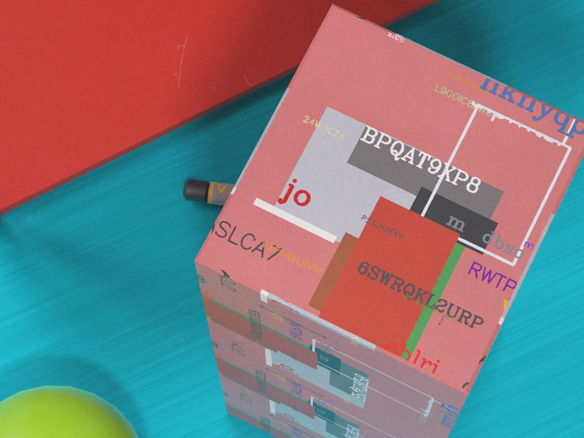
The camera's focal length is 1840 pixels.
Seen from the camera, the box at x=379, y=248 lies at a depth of 42cm.
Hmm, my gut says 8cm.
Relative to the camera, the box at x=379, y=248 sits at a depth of 42cm.
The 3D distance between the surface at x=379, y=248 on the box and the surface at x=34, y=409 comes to 18cm.
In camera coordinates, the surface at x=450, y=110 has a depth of 43cm.
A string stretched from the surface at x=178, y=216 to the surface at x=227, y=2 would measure 8cm.
